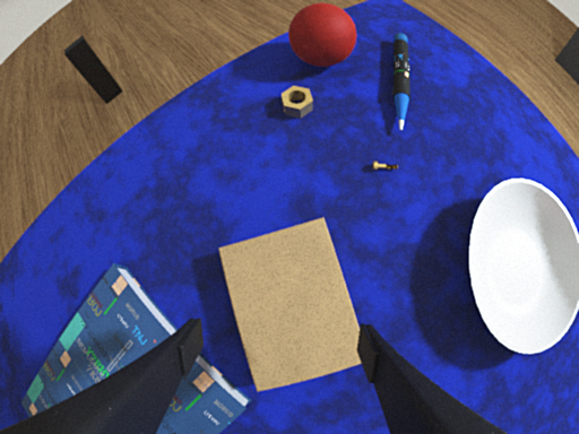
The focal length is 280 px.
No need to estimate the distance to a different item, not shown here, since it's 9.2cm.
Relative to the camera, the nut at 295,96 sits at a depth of 24.7cm.
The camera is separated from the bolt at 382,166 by 22cm.
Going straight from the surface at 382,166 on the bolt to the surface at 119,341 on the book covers 25.2cm.
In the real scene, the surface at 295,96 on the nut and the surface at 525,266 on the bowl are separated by 26.2cm, point to point.
